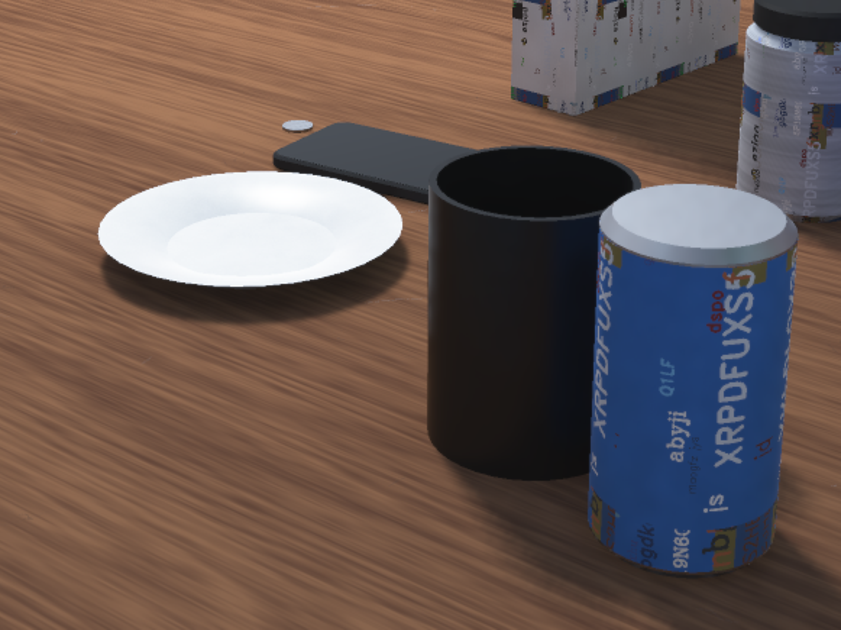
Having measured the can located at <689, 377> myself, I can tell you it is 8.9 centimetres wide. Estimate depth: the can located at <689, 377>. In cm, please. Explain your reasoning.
Physical span = 8.9 cm (from the question)
Edges: (594, 377), (785, 384)
Span in pixels = √((785 - 594)² + (384 - 377)²) = 191 px
Focal length ≈ 1760 px
Distance from the camera = focal length · physical span / span in pixels = 1760 · 8.9 / 191 = 82.0 cm
